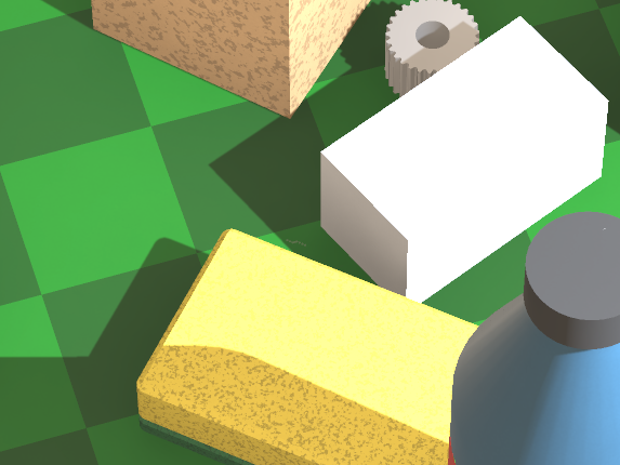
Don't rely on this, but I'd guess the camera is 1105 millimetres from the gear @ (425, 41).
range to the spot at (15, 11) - 1276 millimetres
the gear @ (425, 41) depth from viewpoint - 1259 millimetres
